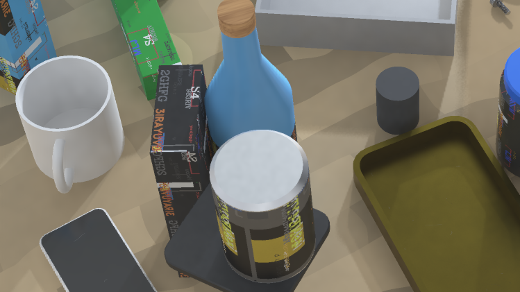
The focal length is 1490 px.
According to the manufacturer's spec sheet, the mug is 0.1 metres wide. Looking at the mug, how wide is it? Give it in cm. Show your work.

Real size ≈ 10.0 cm (from the question)
No estimate is needed, so the answer is 10.0 cm.
